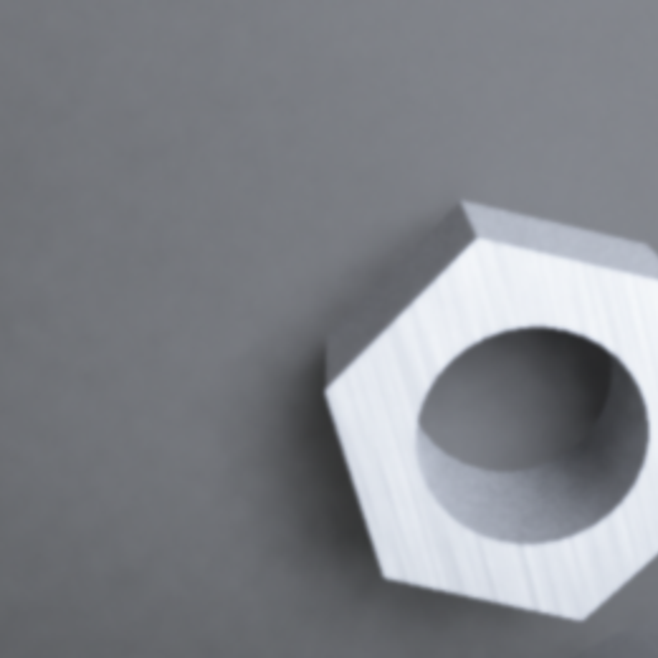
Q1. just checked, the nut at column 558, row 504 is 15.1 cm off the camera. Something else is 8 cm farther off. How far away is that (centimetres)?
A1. That would be 23.1 cm.

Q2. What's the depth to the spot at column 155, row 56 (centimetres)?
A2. The depth is 14.9 cm.

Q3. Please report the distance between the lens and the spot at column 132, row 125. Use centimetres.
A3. Depth: 15.1 cm.

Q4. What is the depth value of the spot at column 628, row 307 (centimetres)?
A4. The camera is 13.6 cm from the spot at column 628, row 307.

